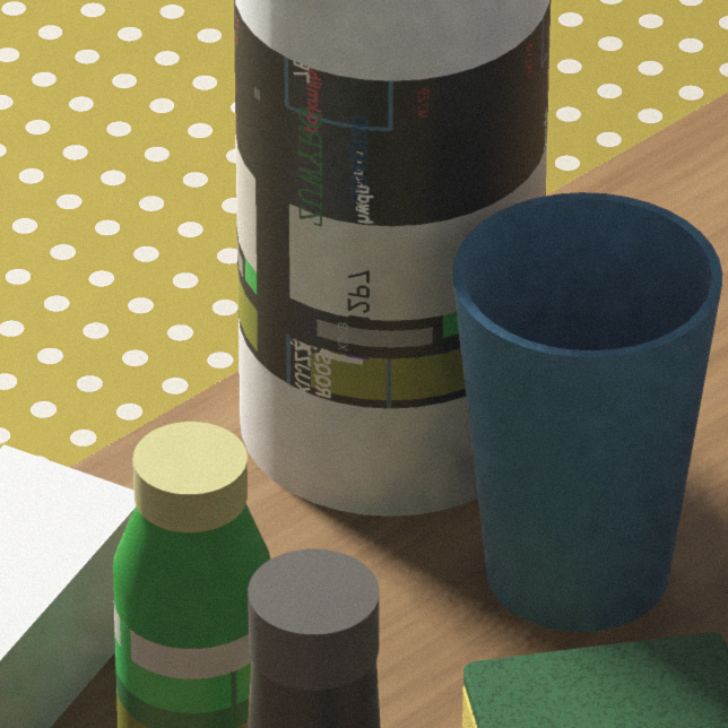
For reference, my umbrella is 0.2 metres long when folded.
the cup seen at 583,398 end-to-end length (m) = 0.12
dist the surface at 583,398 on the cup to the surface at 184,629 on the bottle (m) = 0.13
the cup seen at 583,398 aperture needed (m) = 0.06
